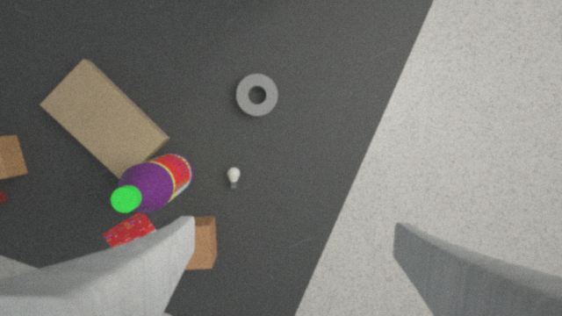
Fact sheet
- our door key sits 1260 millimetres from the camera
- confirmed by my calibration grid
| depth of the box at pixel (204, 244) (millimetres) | 531 |
